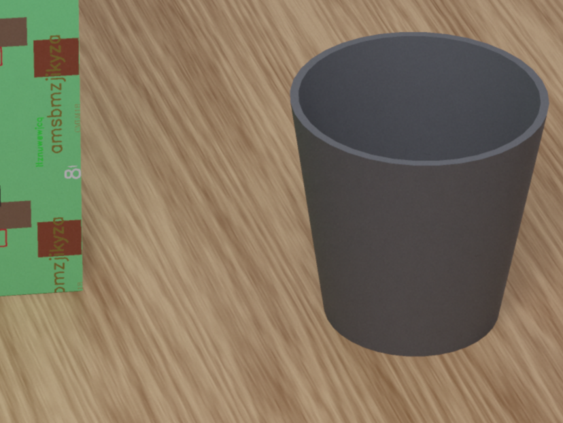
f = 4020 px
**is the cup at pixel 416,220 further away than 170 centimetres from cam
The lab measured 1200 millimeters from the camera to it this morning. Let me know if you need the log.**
No

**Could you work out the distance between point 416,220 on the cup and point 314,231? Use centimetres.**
4 centimetres

